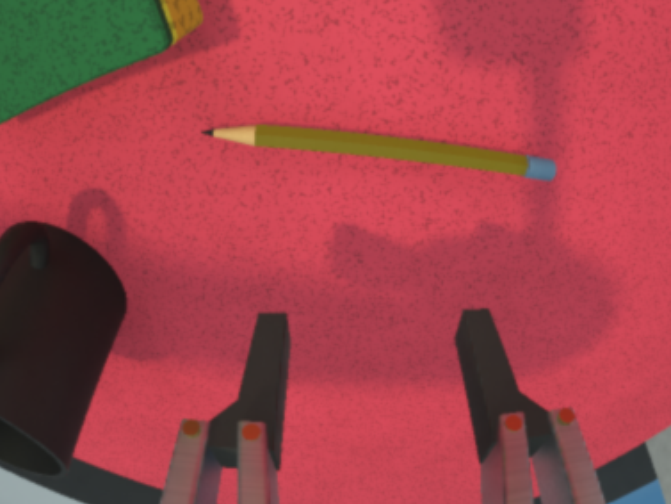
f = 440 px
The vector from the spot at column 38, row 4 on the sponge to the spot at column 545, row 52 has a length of 165 mm.
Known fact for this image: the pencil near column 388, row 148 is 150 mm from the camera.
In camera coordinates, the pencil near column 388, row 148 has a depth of 150 mm.
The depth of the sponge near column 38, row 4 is 87 mm.
